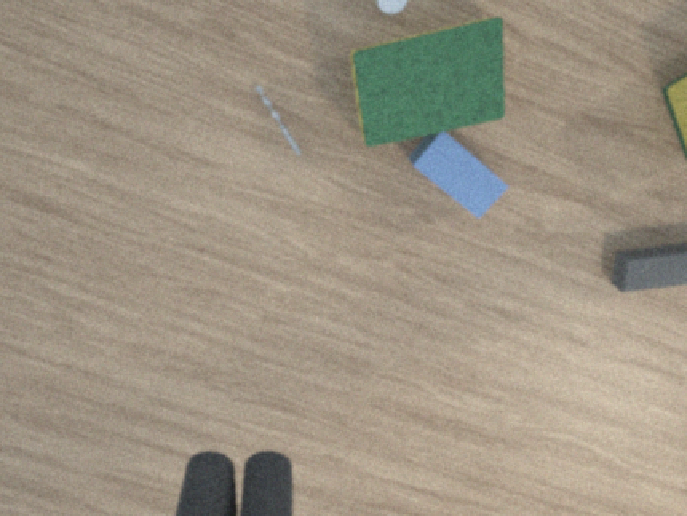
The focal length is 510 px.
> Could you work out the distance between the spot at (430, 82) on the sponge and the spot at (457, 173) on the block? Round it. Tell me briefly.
Looks like 7cm.
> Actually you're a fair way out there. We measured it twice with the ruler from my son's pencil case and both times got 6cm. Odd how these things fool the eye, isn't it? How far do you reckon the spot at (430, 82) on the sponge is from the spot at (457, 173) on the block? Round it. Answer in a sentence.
The stated value is 6cm.
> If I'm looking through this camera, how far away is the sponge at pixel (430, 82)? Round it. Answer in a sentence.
It's 32cm away.
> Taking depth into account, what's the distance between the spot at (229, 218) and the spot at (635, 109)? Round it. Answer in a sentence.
It comes to 28cm.
